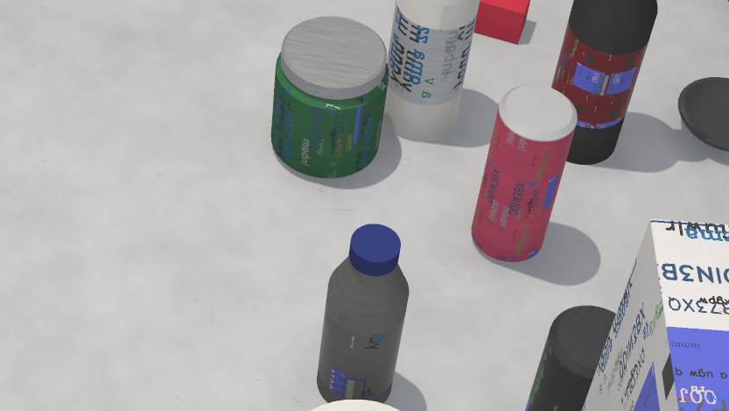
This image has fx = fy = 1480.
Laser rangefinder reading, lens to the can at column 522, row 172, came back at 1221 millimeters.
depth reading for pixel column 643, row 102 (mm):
1470
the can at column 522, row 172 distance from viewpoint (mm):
1221
